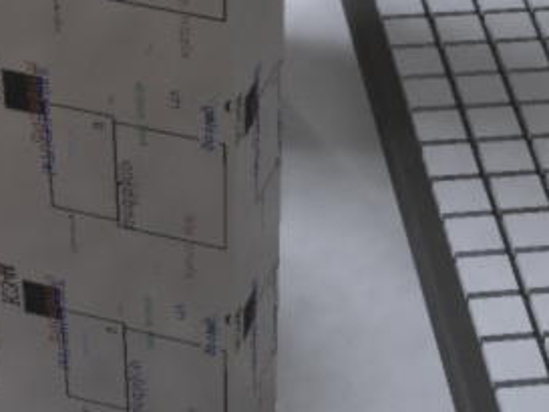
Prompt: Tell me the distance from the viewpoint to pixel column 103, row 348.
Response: Approx. 48.1 cm.

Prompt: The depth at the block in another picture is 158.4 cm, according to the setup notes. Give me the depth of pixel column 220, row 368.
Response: Approx. 47.2 cm.

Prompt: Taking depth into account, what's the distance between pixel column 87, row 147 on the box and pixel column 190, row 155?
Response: Approx. 2.6 cm.

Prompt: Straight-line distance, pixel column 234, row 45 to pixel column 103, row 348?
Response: Approx. 11 cm.

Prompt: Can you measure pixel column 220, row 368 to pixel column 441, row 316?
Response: Approx. 10.1 cm.

